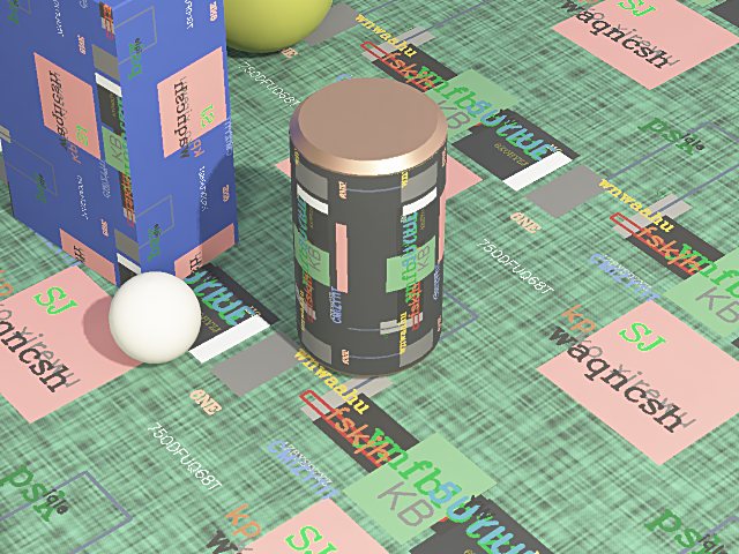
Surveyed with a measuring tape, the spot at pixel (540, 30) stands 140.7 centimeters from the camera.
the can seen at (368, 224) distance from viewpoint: 105 centimeters.
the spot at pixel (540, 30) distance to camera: 140.7 centimeters.
